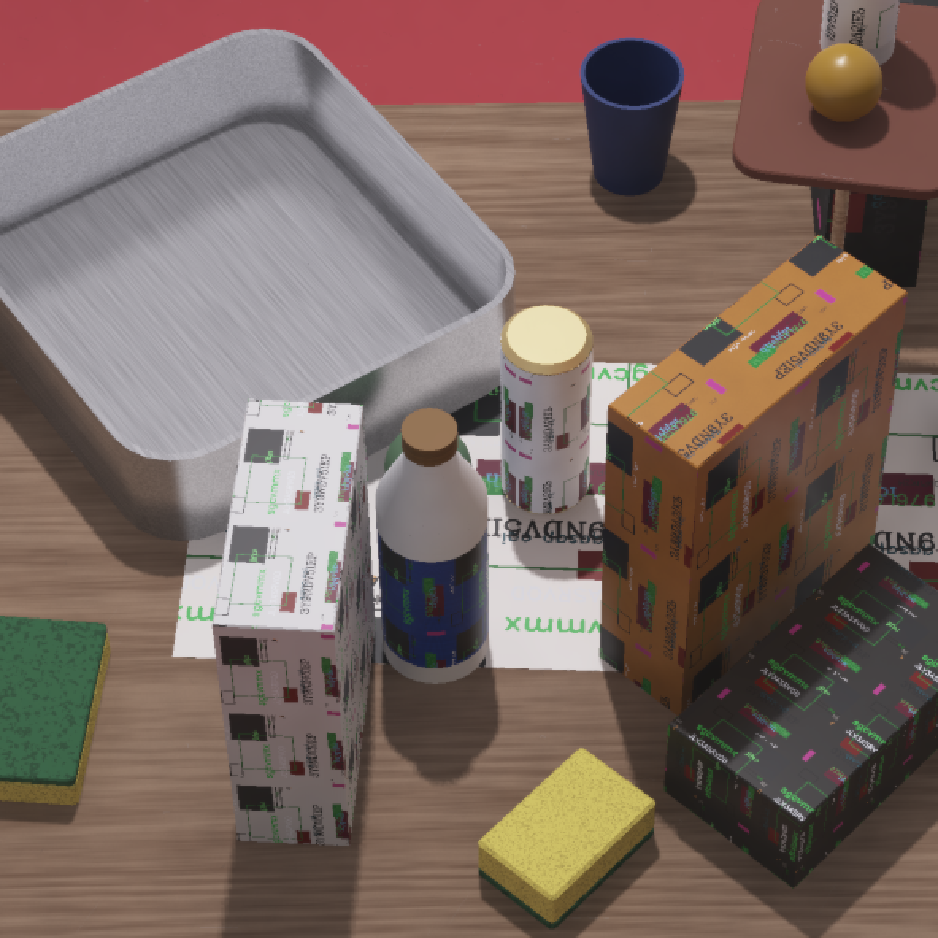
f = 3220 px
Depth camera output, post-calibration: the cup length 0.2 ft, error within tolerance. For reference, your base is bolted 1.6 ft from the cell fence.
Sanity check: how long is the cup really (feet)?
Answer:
0.2 ft.
